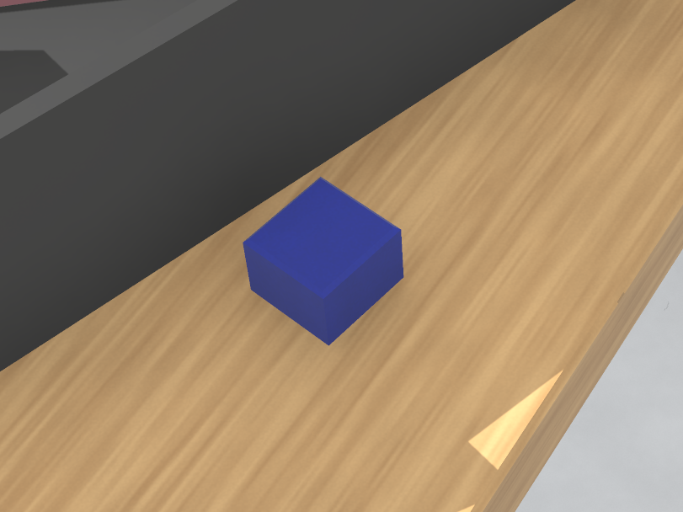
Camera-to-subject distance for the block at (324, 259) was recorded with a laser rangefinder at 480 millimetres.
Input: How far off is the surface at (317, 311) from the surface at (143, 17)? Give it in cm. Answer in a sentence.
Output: From the surface at (143, 17) to the surface at (317, 311) it is 15.6 centimetres.
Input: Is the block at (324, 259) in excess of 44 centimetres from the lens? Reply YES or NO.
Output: YES
